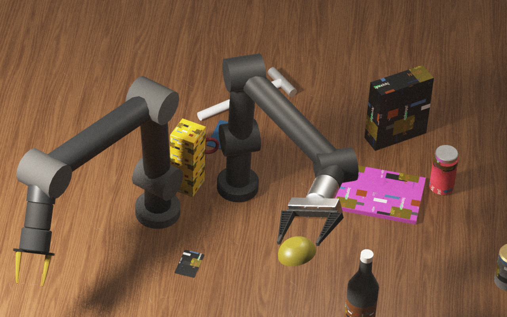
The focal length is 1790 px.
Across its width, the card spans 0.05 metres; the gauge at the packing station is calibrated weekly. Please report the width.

0.05 metres

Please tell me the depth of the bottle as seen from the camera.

Approx. 4.08 metres

